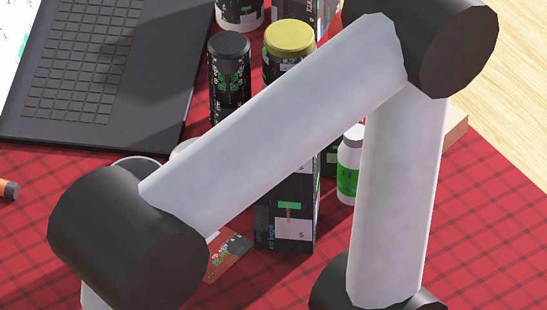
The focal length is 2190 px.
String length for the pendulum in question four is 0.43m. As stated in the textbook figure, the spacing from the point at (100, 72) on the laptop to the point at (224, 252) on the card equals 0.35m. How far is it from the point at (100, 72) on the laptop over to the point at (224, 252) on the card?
0.35m
